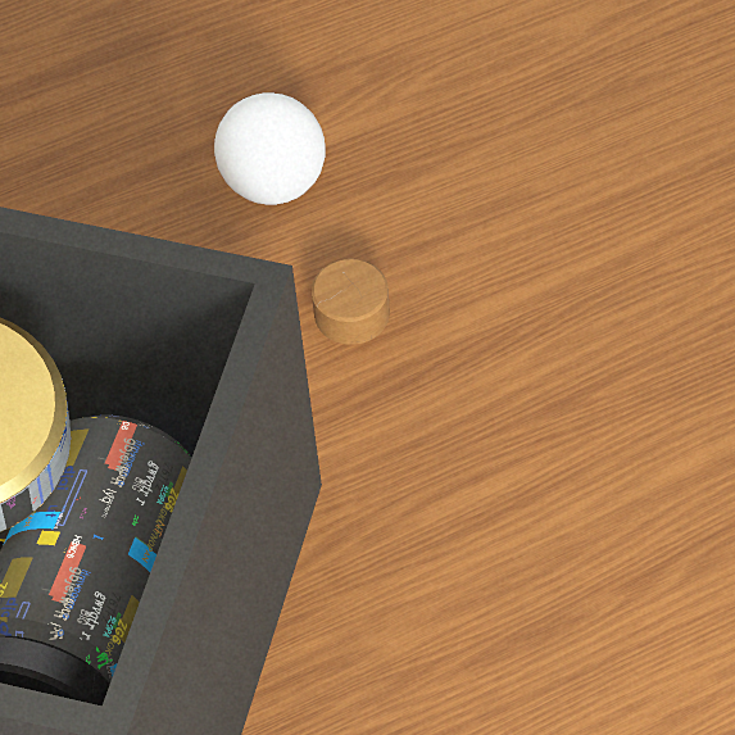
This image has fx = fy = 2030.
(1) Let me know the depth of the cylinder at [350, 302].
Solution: Approximately 94.4 centimeters
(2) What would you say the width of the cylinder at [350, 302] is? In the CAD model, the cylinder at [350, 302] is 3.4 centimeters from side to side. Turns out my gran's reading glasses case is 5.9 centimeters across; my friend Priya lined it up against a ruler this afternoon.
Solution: 3.4 centimeters
